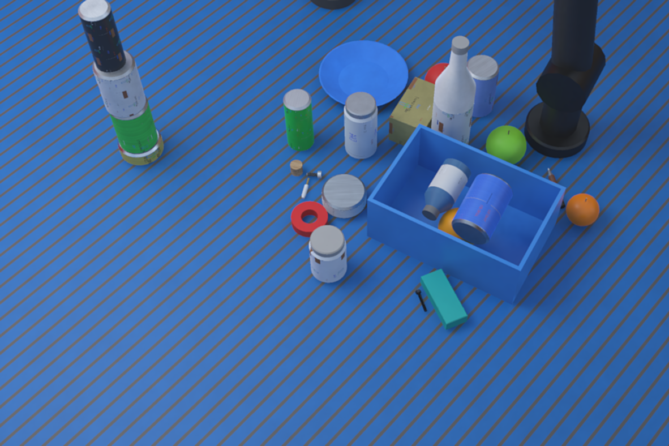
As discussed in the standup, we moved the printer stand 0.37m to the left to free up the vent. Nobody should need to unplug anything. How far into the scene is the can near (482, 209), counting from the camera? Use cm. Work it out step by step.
True size ≈ 12.6 cm
Edge pixels: (465, 240), (499, 177)
Apparent size = √((499 − 465)² + (240 − 177)²) = 72 px
Focal length ≈ 980 px
Distance from the camera = focal length × true size ÷ apparent size = 980 × 12.6 ÷ 72 = 171.5 cm
